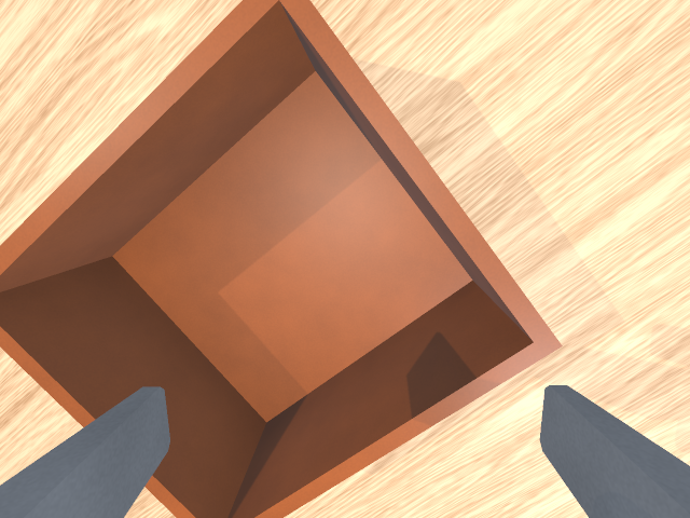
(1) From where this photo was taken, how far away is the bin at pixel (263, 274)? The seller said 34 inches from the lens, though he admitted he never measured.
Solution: Looks like 8 inches.
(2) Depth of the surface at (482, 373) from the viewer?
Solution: I'd say 5 inches.
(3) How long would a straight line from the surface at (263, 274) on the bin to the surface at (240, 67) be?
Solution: They're about 4 inches apart.
